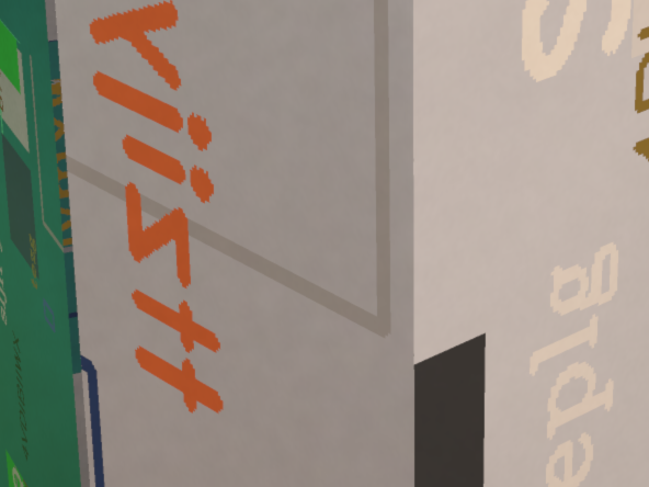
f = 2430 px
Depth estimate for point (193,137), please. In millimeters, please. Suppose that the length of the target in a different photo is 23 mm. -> 234 mm
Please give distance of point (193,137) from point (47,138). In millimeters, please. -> 75 mm
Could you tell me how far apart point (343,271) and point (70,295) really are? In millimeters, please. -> 97 mm
